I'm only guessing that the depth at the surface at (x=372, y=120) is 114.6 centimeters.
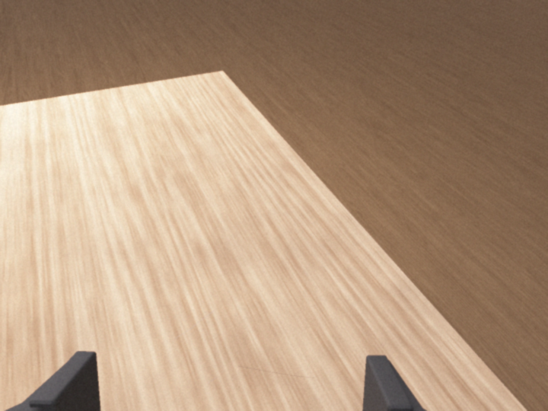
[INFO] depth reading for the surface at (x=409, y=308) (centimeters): 28
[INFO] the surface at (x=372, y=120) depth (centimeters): 181.8
